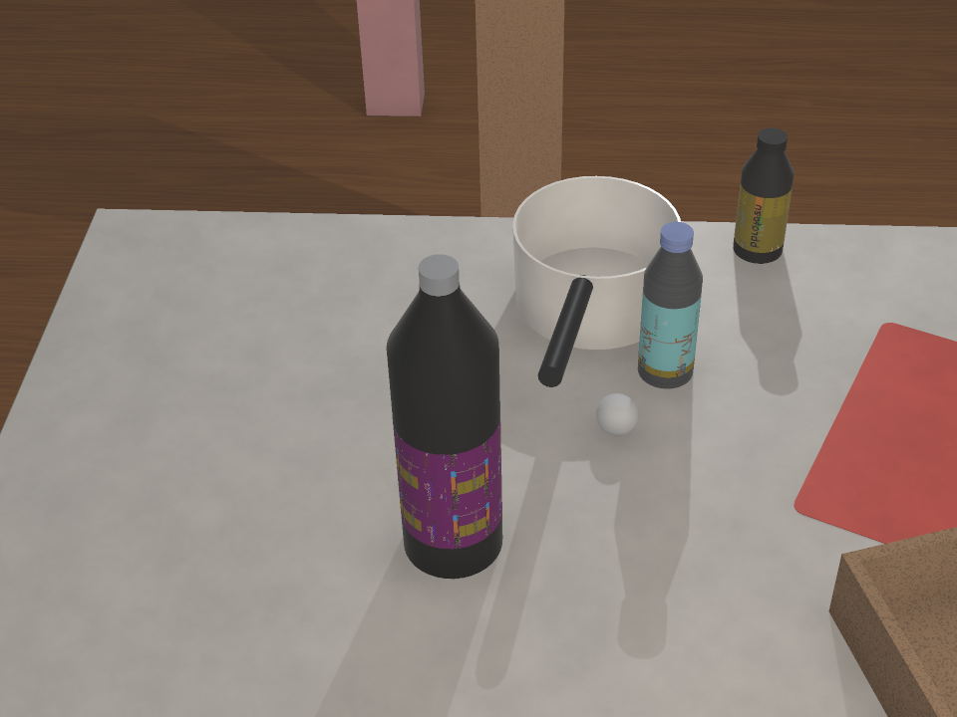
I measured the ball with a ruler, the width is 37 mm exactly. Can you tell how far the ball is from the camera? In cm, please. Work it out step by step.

Actual span = 3.7 cm (given)
Edge pixels: (596, 414), (637, 414)
Span in pixels = 637 − 596 = 41 px
Focal length ≈ 1460 px
Depth = focal length × actual span / span in pixels = 1460 × 3.7 / 41 = 131.8 cm
